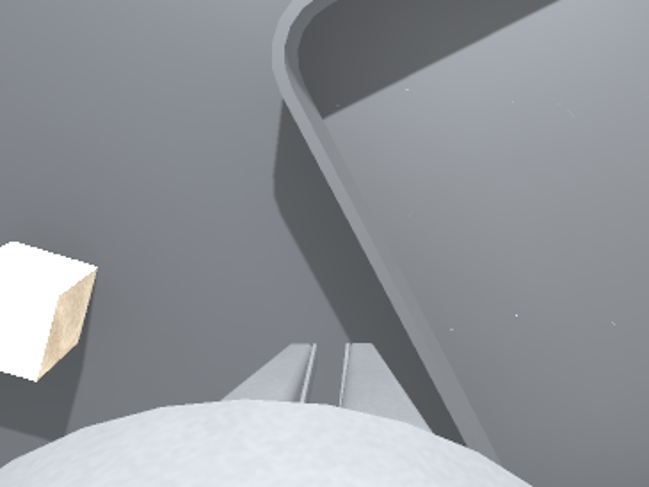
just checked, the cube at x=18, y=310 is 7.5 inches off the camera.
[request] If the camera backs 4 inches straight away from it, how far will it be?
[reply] 11.5 inches
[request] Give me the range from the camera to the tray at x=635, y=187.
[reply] 7.5 inches
